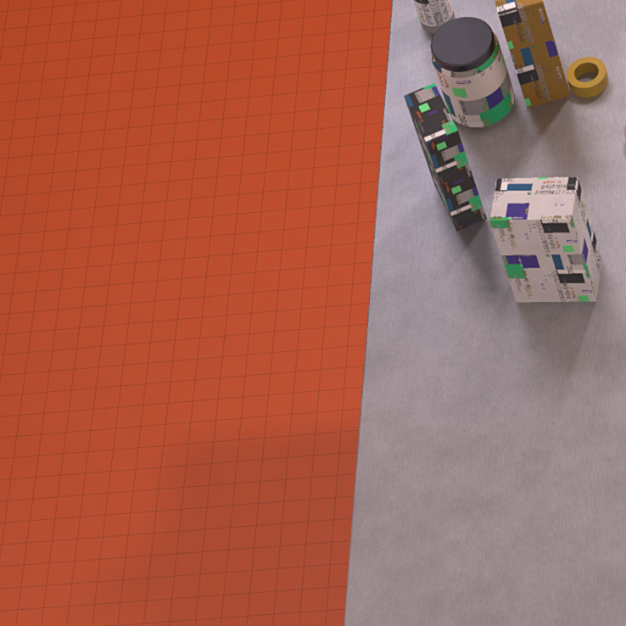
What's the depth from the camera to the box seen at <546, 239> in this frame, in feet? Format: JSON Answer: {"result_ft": 16}
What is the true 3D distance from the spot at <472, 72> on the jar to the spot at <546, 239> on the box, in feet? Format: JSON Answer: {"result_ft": 1}
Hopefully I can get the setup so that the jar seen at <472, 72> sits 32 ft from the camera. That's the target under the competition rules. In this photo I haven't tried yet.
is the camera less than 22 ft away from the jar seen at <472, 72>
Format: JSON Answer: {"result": true}
